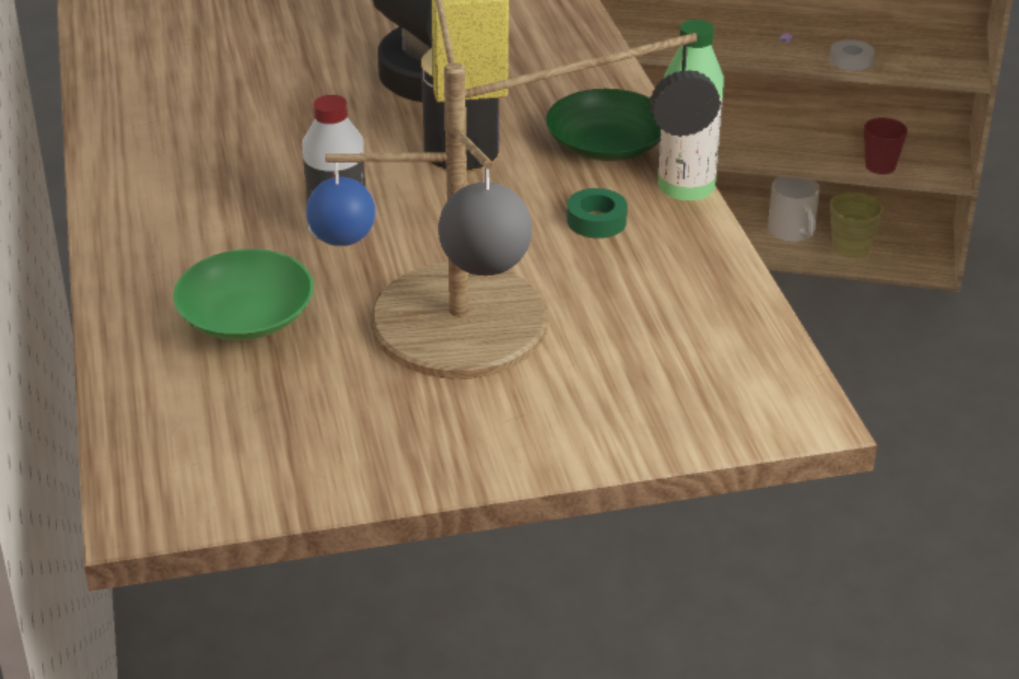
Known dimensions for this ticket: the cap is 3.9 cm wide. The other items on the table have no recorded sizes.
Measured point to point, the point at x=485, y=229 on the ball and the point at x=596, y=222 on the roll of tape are 29.1 cm apart.
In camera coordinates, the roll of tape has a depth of 114.5 cm.
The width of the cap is 3.9 cm.
